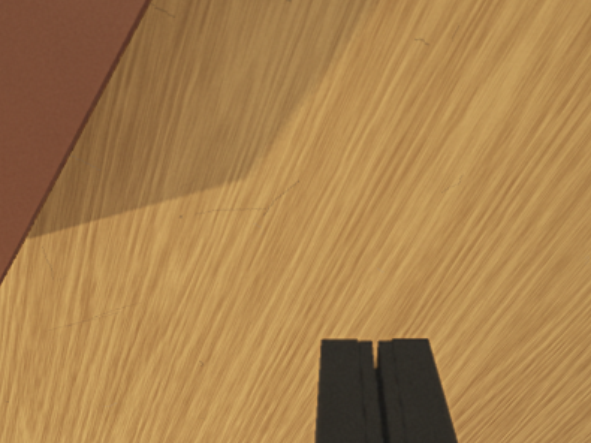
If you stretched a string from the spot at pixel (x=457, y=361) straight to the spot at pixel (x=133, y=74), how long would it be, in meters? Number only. 0.18
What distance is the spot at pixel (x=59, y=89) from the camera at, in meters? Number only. 0.147
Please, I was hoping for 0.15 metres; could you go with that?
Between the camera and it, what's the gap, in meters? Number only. 0.147
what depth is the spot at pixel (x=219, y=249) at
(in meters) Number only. 0.228
